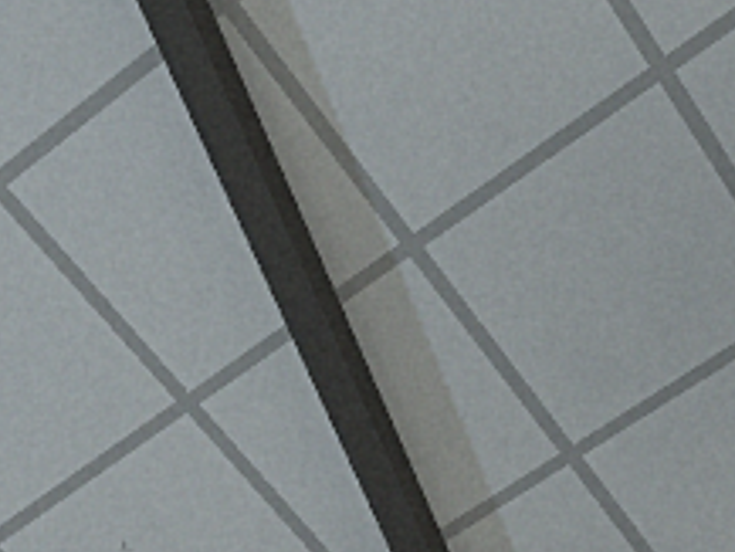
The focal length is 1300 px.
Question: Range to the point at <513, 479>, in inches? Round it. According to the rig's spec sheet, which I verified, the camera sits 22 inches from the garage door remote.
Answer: 7 inches

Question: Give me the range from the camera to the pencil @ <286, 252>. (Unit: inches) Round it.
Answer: 6 inches

